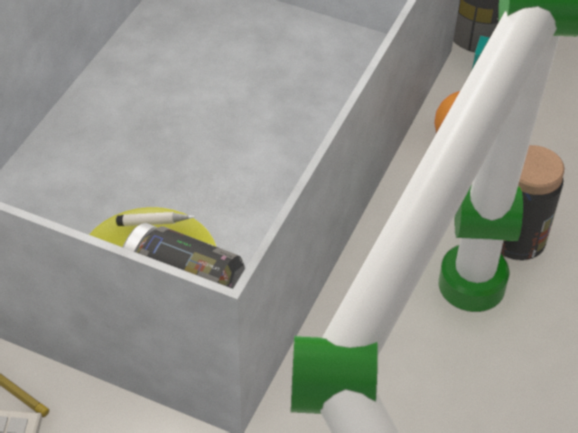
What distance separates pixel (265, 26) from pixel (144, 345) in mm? 564
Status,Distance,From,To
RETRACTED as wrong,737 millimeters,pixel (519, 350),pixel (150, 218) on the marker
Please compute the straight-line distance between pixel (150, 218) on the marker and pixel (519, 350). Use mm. 403
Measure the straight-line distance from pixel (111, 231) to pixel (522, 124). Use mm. 470
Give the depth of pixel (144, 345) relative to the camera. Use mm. 1072
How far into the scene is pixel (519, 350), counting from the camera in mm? 1188
